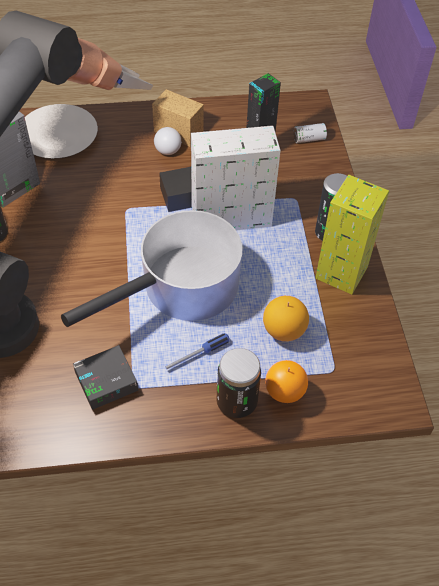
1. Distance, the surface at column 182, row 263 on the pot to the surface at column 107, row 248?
14.4 cm.
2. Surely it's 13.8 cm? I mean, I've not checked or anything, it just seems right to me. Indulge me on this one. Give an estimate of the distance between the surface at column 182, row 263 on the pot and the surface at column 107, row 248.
14.4 cm.
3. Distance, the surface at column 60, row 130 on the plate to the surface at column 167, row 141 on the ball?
24 cm.
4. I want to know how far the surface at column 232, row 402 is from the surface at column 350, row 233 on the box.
33.5 cm.
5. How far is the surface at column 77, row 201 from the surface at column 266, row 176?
38.2 cm.
